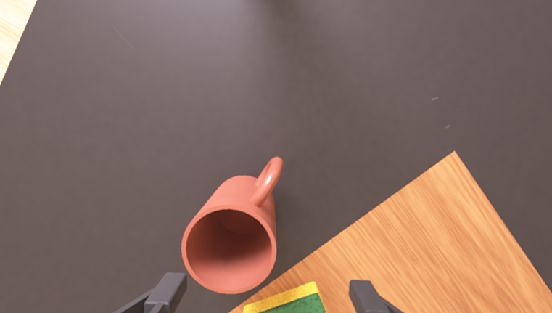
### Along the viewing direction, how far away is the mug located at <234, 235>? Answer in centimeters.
26.6cm.

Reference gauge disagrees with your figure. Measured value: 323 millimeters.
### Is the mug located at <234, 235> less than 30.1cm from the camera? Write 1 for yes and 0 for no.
0

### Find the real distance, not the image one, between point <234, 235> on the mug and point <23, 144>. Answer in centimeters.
29.3cm.

